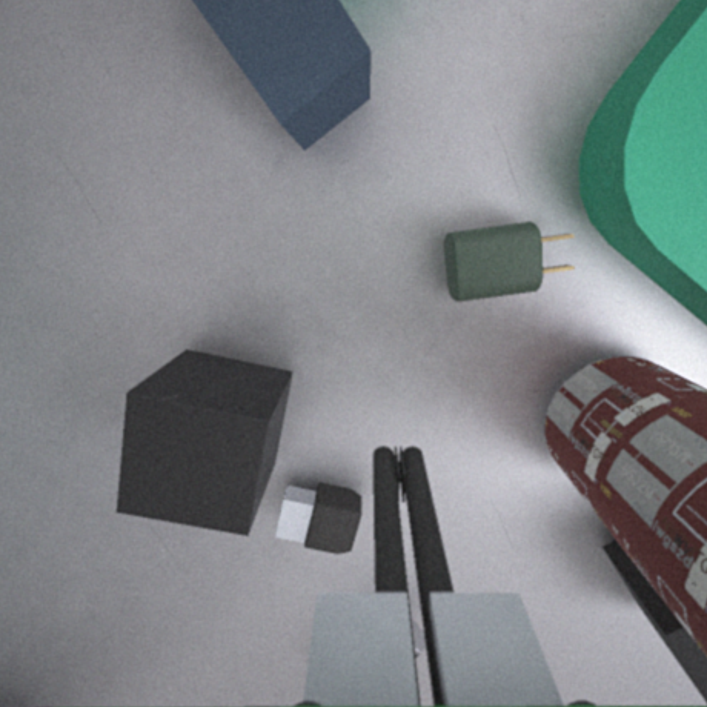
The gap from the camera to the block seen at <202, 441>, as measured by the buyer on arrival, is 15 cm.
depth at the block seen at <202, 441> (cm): 15
